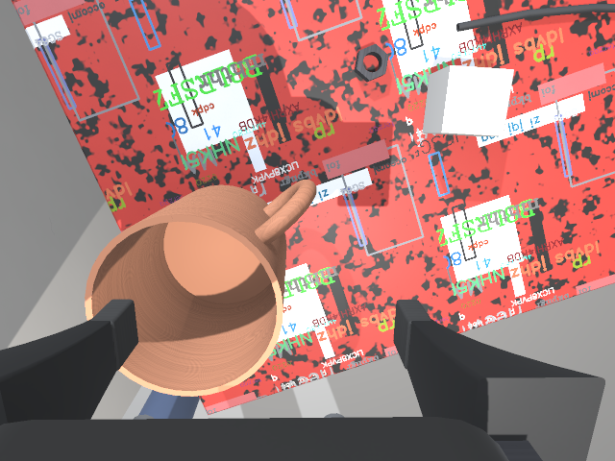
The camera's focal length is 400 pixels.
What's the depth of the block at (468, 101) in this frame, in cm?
~23.4 centimetres
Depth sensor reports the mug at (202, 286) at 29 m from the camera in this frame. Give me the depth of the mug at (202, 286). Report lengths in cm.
About 29.1 centimetres, going by the photo. Is 29 m a typo?
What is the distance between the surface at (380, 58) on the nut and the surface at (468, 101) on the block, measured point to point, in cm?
~6.4 centimetres
